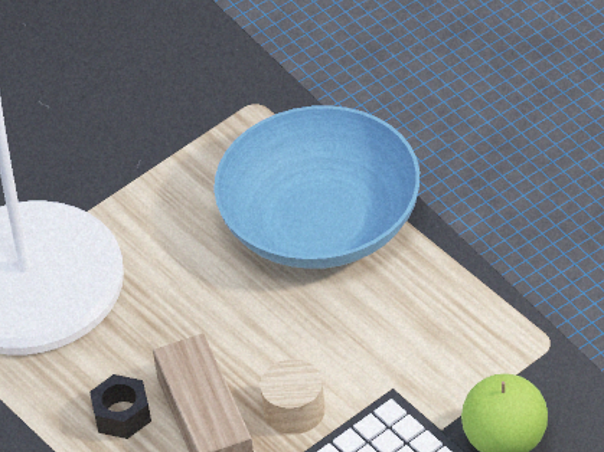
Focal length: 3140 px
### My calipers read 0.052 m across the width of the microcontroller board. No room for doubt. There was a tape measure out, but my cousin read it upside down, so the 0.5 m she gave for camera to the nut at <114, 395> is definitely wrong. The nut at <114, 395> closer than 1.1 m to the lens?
no

